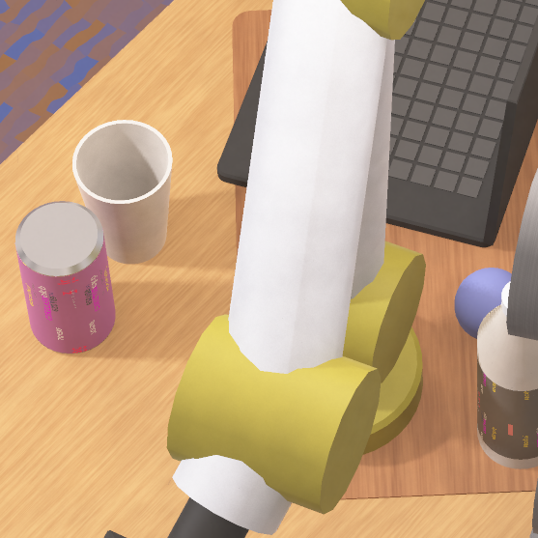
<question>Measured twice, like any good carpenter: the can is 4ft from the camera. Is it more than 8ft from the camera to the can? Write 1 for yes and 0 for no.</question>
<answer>0</answer>
